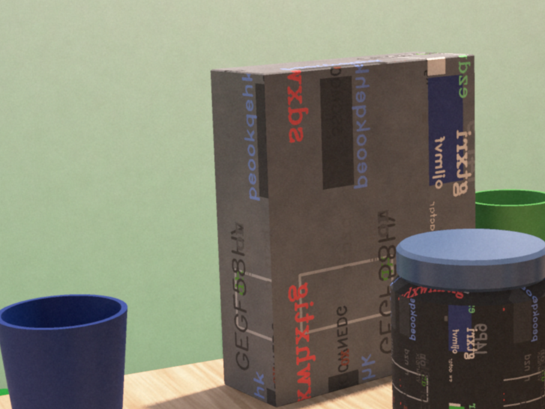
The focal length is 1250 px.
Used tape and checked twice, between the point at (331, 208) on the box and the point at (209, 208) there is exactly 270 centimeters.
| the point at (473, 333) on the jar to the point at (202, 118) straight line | 287.1 centimeters |
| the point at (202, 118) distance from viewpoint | 341.2 centimeters |
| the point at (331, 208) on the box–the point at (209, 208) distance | 270 centimeters |
